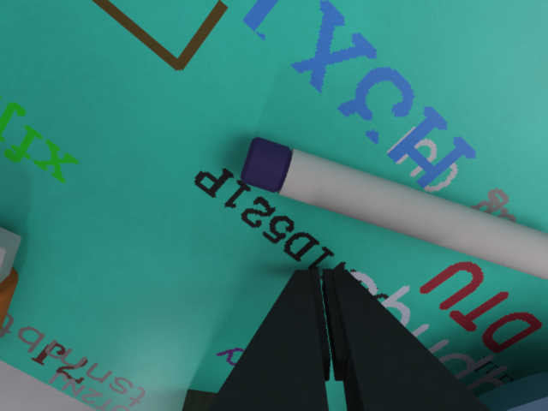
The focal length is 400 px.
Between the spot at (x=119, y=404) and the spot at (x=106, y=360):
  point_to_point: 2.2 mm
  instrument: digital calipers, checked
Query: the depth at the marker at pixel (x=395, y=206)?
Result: 8.9 centimeters
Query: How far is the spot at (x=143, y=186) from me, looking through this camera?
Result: 10.2 centimeters
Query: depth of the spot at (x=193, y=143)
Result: 9.6 centimeters
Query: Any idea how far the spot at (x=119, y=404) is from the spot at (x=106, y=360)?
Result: That 2.2 mm doesn't fit this picture. I'd estimate 2.2 centimeters.
